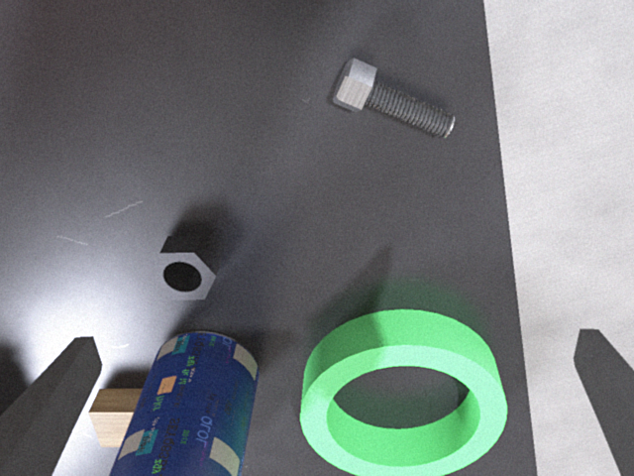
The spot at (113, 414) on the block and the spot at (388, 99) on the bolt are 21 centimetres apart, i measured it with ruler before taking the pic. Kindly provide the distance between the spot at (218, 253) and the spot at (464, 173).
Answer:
roughly 11 centimetres
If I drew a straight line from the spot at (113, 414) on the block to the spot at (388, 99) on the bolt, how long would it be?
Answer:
21 centimetres
